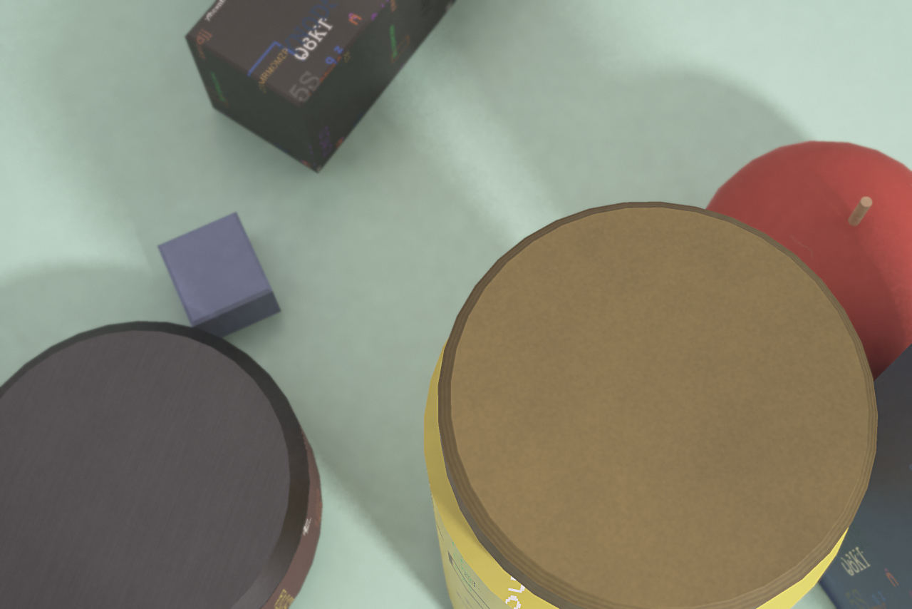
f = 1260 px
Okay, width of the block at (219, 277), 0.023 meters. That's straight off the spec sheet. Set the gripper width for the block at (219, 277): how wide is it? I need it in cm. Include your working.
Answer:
Actual span = 2.3 cm (your figure)
So the width is 2.3 cm.
